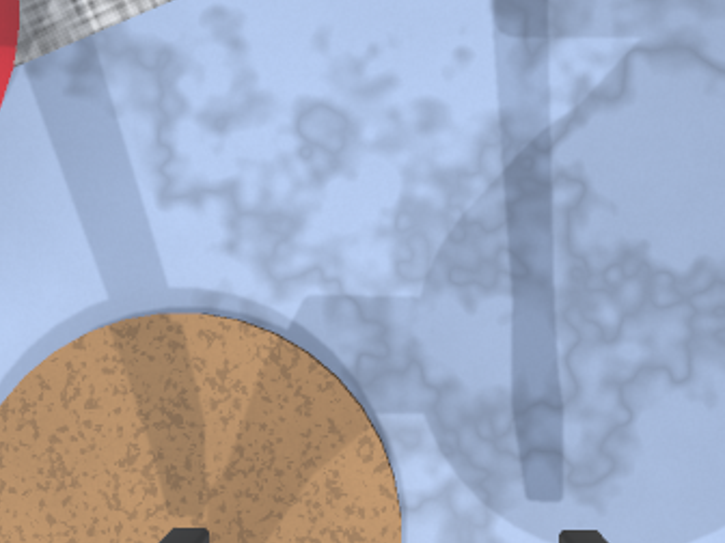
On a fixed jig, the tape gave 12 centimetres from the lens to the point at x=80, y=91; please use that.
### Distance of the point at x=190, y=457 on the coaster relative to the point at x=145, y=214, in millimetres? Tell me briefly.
Straight line: 38 millimetres.

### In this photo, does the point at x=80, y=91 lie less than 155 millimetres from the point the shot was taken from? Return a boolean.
true

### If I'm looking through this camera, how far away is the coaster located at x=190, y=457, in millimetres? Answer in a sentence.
It's 114 millimetres away.

